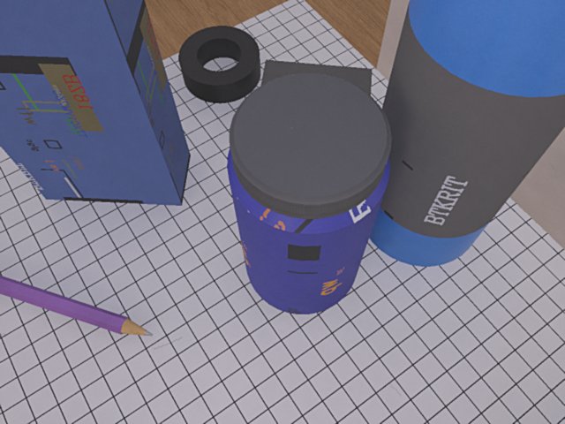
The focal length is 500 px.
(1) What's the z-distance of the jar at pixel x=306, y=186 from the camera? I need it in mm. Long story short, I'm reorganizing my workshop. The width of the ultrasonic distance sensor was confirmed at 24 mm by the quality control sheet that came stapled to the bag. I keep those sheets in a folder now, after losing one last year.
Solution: Measured from the camera, the jar at pixel x=306, y=186 is 174 mm away.
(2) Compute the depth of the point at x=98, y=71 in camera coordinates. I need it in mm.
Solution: The distance between the lens and the point at x=98, y=71 is 215 mm.
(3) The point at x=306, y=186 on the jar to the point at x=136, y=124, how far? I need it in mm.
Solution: A straight line from the point at x=306, y=186 on the jar to the point at x=136, y=124 would be 114 mm long.
